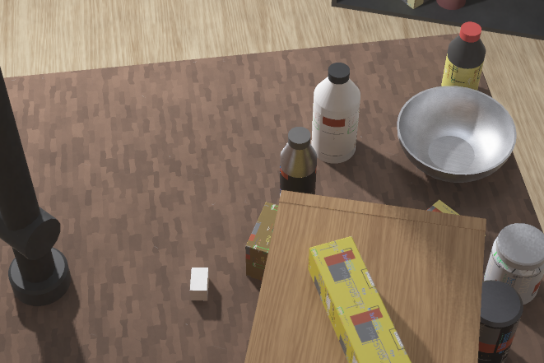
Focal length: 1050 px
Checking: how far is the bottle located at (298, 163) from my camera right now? 55.1 in
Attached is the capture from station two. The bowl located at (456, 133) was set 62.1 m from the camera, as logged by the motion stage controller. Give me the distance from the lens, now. Roughly 62.1 in. The 62.1 m figure must have the wrong number or unit.
